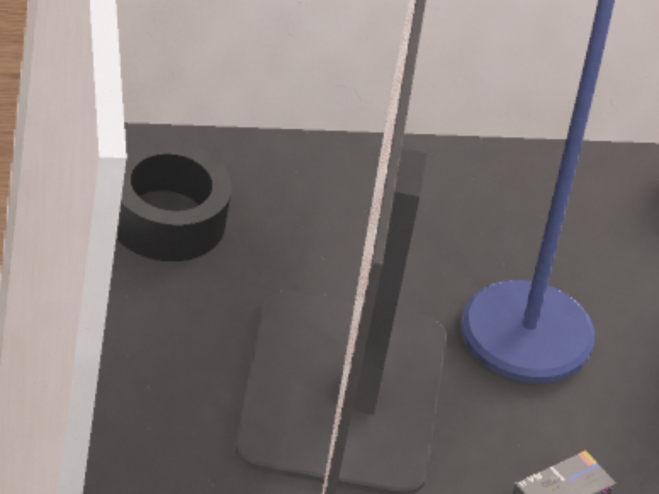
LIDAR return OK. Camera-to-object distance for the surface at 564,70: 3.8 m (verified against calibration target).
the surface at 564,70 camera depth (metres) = 3.8
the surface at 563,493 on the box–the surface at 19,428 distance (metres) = 0.5
